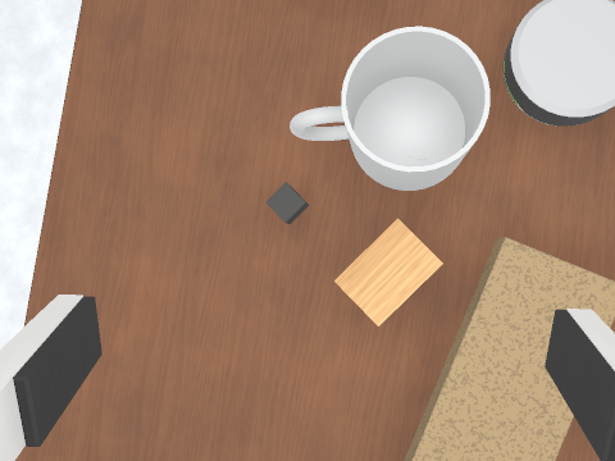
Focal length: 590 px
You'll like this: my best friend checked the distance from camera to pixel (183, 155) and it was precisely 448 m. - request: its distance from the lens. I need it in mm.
About 448 millimetres, going by the photo. Is 448 m a typo?
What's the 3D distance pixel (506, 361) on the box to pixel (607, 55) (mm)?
210 millimetres.
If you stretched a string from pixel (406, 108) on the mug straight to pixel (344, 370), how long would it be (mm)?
195 millimetres.
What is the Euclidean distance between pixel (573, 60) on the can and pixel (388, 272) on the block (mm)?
184 millimetres.
